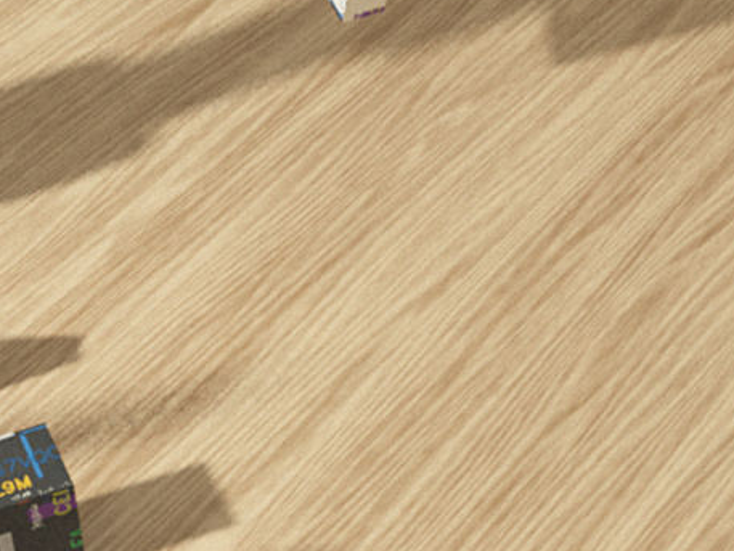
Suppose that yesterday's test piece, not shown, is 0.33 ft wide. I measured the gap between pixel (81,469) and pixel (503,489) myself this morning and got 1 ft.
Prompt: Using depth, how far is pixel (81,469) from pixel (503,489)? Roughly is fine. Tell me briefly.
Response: 1 ft, as you mentioned.

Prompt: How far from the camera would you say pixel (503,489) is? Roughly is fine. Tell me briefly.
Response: Depth: 6 ft.

